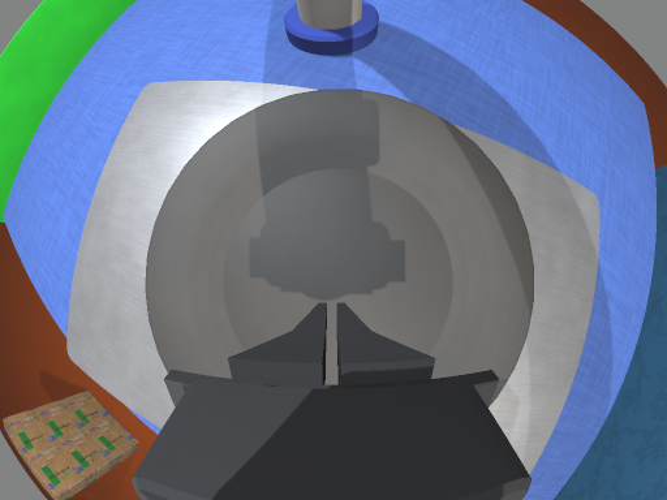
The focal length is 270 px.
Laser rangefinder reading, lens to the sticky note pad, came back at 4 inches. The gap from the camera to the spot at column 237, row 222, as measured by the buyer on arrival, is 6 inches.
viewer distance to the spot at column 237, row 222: 6 inches.
